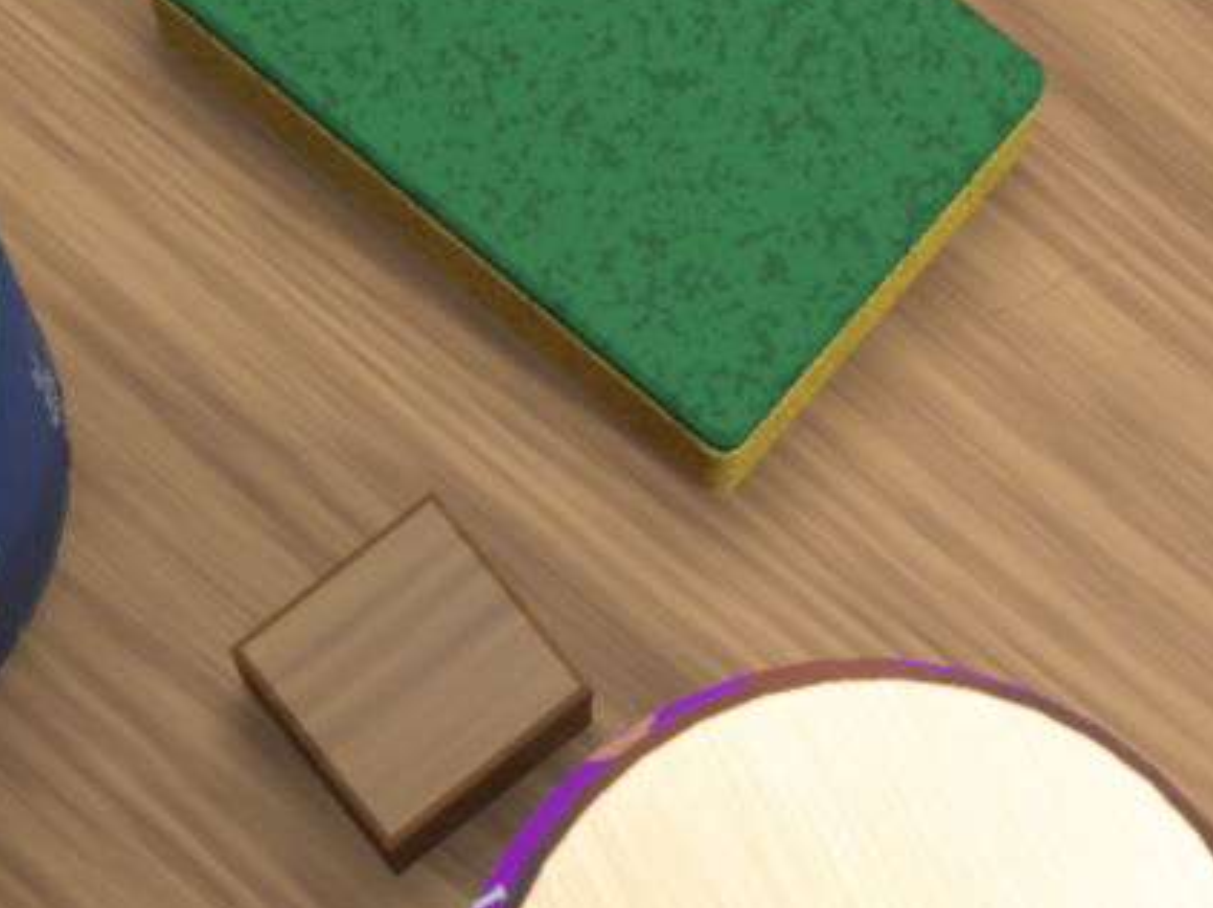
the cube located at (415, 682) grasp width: 30 mm
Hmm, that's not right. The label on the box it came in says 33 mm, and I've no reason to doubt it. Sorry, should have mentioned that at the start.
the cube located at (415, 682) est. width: 33 mm
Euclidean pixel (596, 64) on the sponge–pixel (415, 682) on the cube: 82 mm
